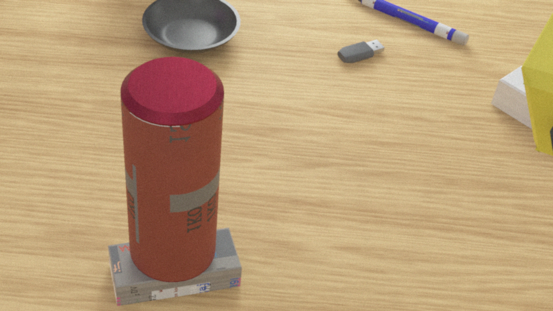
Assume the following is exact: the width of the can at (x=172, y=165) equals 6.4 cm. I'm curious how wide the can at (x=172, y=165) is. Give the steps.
Real size = 6.4 cm (from the question)
No estimate is needed, so the answer is 6.4 cm.
